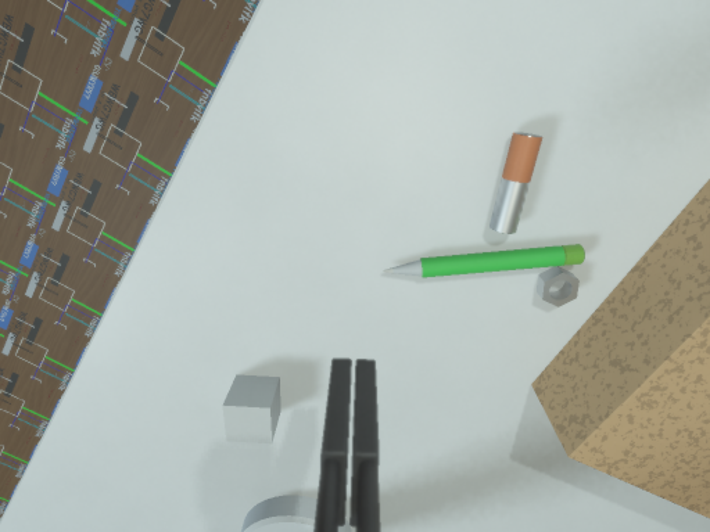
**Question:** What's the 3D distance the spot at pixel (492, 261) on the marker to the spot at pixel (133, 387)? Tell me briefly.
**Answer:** Roughly 0.252 m in a straight line.

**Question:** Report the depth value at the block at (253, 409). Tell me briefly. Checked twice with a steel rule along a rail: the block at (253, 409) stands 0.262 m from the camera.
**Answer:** The depth is 0.262 m.

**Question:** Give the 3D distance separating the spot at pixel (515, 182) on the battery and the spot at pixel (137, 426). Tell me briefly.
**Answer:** I get 0.301 m.

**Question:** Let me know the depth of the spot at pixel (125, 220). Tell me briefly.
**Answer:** The depth is 0.995 m.

